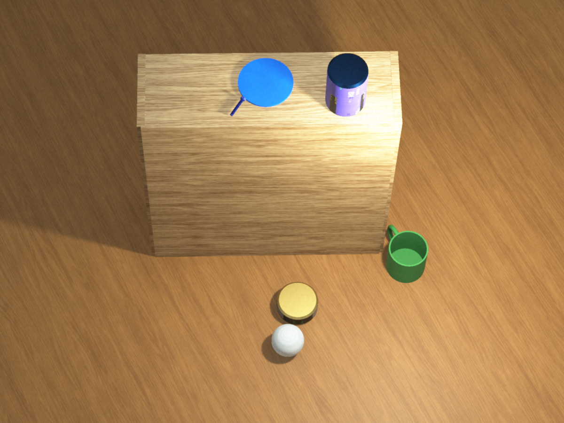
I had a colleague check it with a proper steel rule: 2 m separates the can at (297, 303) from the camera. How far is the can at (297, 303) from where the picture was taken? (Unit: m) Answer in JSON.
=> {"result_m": 2}
